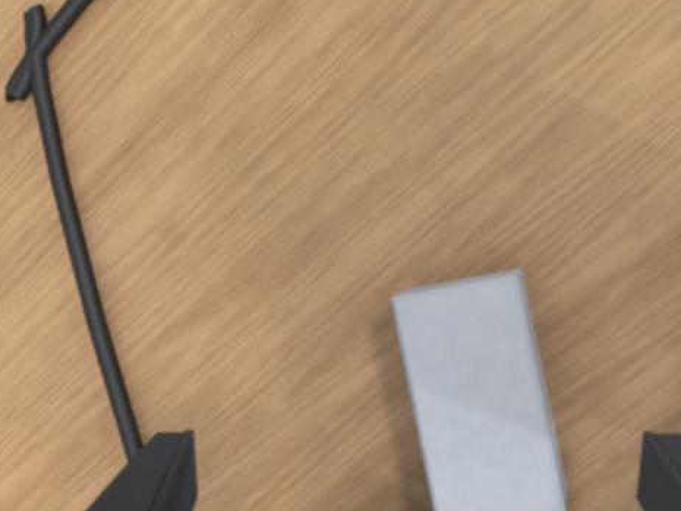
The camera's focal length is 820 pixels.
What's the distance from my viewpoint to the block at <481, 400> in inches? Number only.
7.4
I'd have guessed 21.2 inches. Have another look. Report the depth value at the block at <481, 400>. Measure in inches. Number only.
7.4
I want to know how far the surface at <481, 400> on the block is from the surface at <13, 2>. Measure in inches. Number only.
6.9
